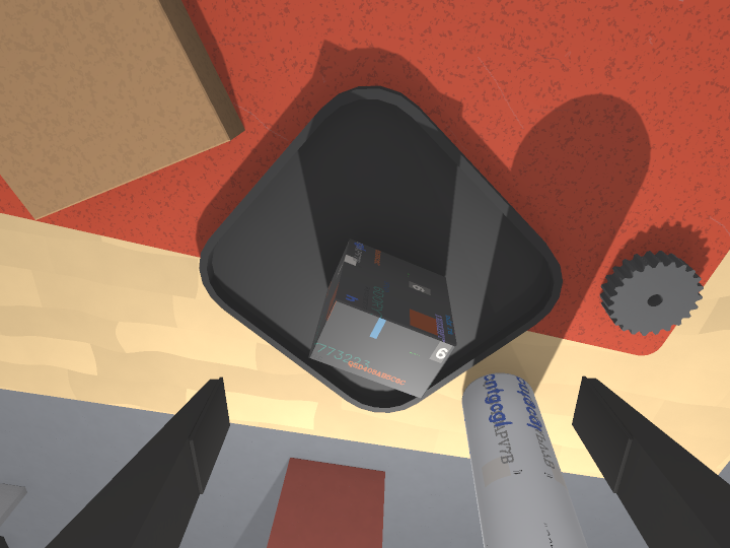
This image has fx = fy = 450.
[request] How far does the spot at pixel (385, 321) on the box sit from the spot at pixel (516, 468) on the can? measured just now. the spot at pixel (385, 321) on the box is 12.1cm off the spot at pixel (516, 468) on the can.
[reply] 12.1cm
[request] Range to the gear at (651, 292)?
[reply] Around 27.1cm
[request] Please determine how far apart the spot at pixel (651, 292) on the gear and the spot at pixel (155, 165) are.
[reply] Around 29.7cm
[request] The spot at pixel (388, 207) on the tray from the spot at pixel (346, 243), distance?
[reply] Around 3.6cm
